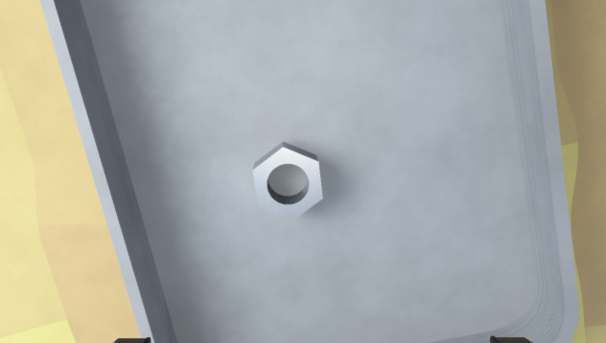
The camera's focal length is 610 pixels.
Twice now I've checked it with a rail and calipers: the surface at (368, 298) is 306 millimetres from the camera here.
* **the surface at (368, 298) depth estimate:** 306 millimetres.
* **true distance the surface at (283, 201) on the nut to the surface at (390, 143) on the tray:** 58 millimetres.
